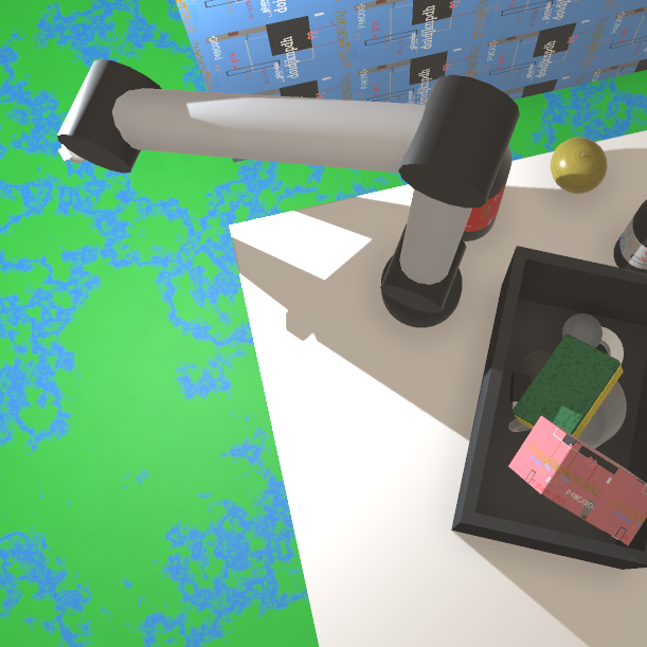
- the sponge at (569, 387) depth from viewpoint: 122.2cm.
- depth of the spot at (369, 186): 214.8cm.
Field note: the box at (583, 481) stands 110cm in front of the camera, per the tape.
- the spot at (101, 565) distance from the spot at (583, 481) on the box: 110.3cm.
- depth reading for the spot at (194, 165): 212.7cm.
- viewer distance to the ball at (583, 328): 129cm.
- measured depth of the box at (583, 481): 110cm.
